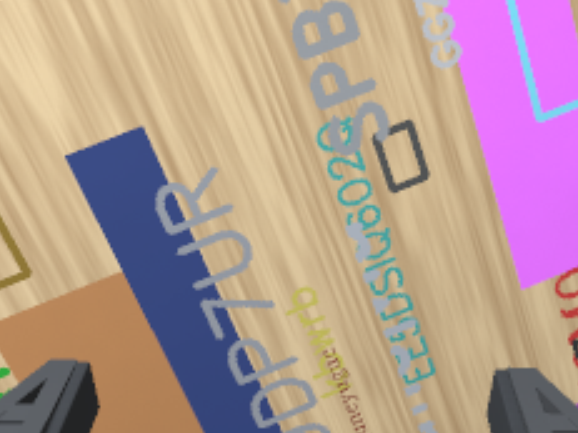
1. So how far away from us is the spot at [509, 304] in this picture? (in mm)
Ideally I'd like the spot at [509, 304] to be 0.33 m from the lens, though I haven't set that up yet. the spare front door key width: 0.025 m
approximately 207mm
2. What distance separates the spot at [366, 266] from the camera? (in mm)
approximately 197mm
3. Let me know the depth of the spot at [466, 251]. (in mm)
approximately 200mm
